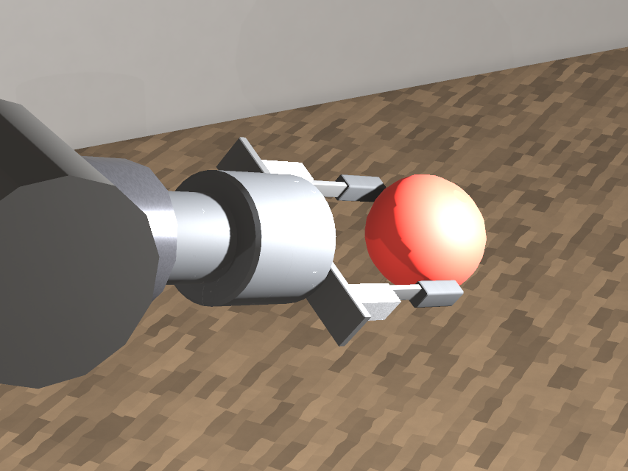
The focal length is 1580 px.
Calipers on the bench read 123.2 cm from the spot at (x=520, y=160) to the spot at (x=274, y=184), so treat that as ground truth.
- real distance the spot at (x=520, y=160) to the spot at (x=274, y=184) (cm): 123.2
